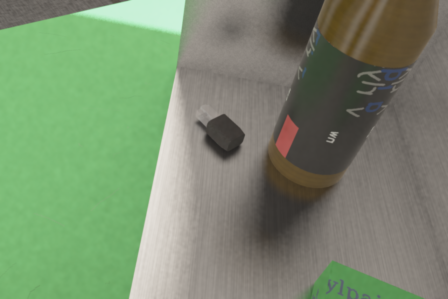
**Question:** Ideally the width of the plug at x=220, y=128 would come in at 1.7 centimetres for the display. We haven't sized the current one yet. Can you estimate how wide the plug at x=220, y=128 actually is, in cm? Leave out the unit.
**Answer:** 1.9

